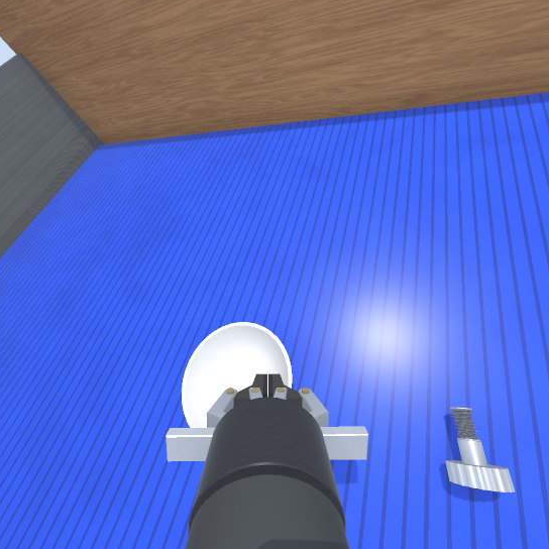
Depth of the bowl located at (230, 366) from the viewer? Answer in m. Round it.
0.22
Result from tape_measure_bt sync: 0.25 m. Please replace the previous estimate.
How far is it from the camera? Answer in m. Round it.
0.25
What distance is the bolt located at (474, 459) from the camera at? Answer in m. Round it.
0.16
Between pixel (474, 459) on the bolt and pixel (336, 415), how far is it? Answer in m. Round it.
0.09
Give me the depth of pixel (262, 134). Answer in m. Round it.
0.44
